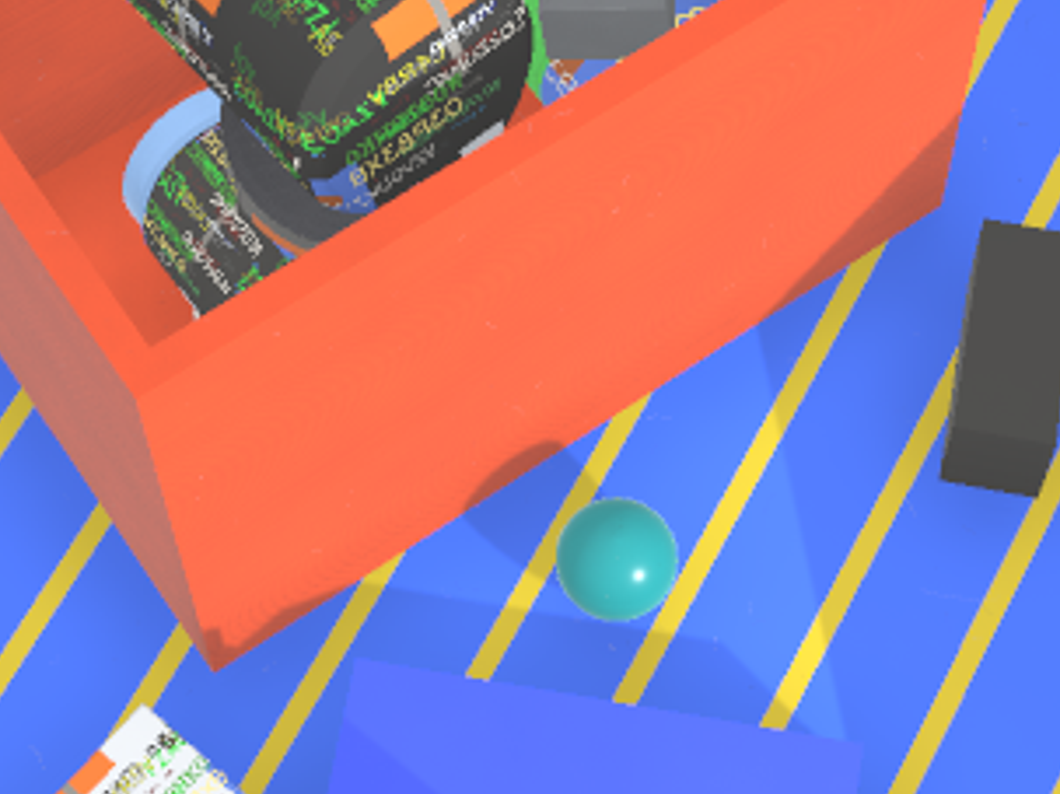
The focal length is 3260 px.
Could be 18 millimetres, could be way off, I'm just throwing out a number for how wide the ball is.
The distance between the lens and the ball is 1037 millimetres.
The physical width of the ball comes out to 38 millimetres.
